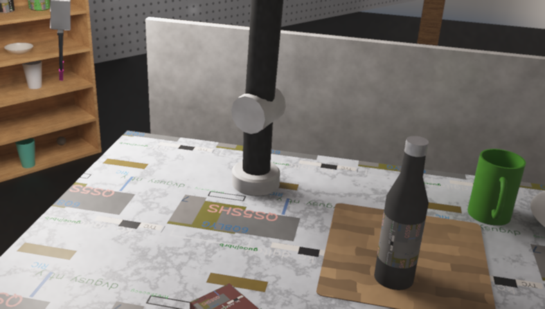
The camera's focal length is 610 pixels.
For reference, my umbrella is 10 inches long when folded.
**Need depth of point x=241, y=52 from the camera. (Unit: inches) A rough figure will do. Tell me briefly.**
It's roughly 55 inches from the lens.

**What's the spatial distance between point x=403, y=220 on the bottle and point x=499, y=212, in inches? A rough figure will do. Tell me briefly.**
They're about 11 inches apart.

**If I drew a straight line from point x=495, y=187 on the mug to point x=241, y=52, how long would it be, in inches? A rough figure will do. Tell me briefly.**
My estimate is 25 inches.

